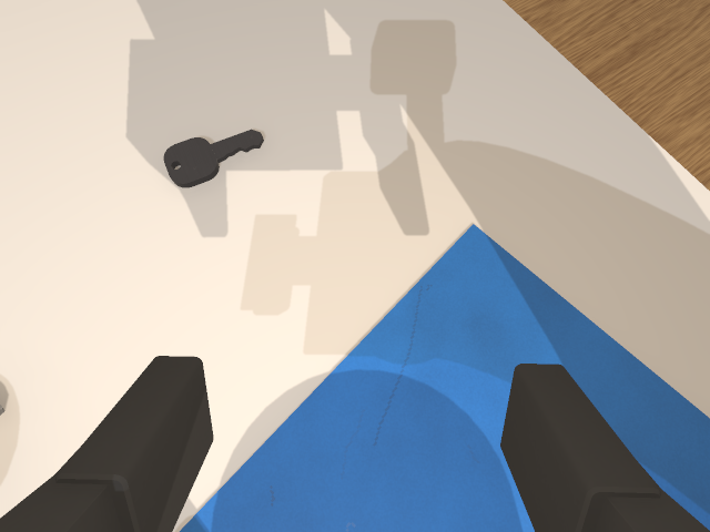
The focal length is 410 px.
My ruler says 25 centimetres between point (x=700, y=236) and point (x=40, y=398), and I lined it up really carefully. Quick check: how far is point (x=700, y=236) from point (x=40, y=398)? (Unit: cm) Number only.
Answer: 25
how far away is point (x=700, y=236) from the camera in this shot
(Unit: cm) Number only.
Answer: 16
